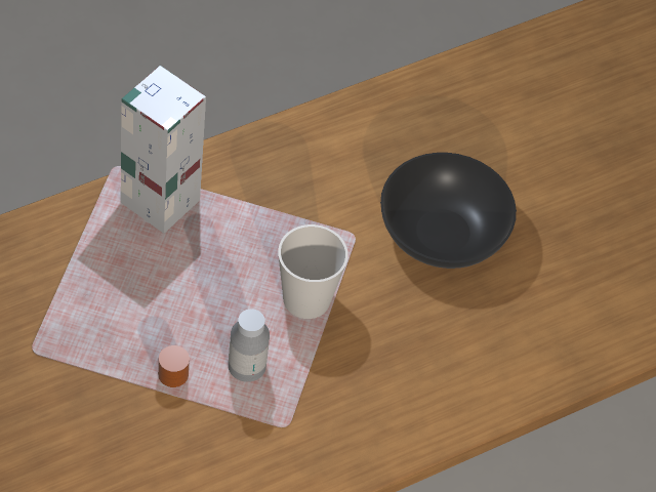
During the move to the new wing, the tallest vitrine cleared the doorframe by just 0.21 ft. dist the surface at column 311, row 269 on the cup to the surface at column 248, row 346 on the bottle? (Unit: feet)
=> roughly 0.6 ft
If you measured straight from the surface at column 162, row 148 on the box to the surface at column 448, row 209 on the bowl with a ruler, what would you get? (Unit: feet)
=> roughly 1.3 ft
